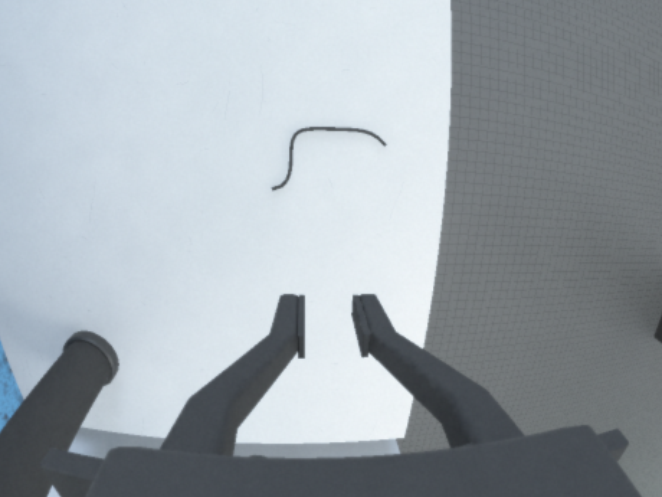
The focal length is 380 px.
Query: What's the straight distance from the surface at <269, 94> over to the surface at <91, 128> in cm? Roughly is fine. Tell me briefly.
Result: Just about 22 cm.
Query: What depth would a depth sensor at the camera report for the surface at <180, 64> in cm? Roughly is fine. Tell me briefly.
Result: The depth is 37 cm.
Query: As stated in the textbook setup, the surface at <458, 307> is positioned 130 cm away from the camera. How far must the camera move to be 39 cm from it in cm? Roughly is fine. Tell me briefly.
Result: Going by the figure you gave, it's 91 cm.
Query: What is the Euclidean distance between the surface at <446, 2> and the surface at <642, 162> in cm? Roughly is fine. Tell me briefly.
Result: 142 cm
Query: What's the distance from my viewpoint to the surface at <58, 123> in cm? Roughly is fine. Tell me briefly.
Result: Depth: 38 cm.
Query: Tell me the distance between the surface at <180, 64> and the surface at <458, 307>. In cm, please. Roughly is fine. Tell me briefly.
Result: Straight line: 119 cm.
